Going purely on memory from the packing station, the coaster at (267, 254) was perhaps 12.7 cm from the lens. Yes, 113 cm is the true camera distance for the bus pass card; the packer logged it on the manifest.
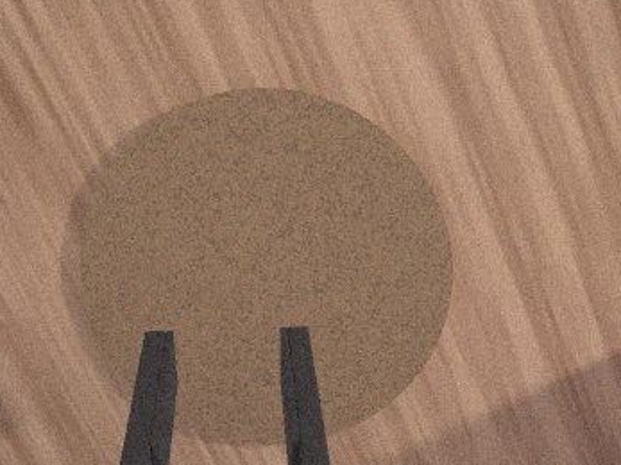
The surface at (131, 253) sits 17.7 cm from the camera.
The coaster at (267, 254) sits 17.6 cm from the camera.
